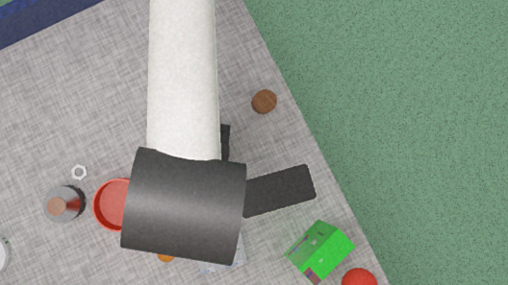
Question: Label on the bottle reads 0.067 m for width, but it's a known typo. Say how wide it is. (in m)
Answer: About 0.057 m

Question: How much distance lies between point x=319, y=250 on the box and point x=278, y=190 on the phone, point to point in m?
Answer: About 0.197 m

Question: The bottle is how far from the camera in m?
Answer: About 1.161 m

